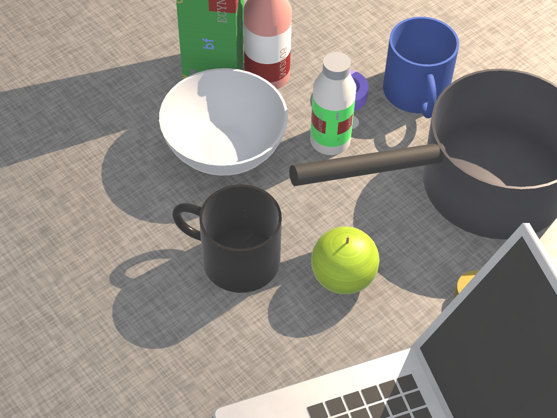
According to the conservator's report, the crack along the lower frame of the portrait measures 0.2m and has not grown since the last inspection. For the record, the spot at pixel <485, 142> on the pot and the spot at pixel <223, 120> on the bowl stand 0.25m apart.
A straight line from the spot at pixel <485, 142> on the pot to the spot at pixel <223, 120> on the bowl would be 0.25m long.
